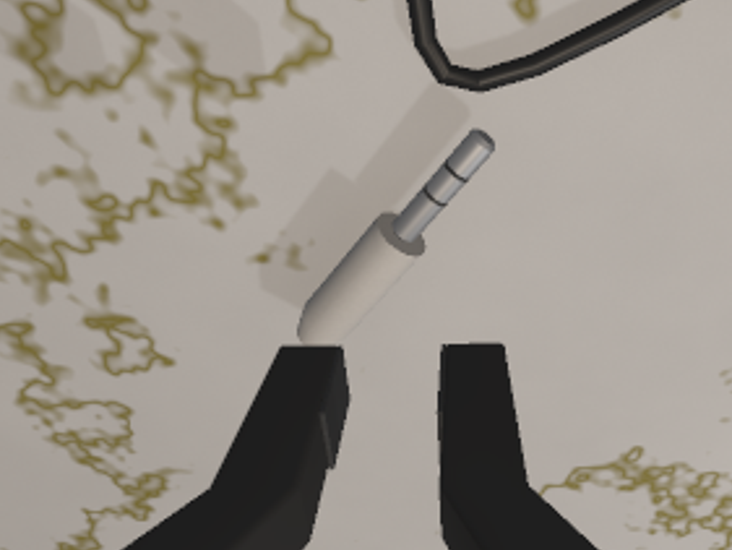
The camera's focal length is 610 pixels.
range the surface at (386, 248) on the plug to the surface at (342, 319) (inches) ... 0.9
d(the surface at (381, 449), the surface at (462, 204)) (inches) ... 3.5
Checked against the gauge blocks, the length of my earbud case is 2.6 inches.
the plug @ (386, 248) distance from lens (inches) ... 5.2
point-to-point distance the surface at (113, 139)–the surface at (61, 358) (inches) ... 2.8
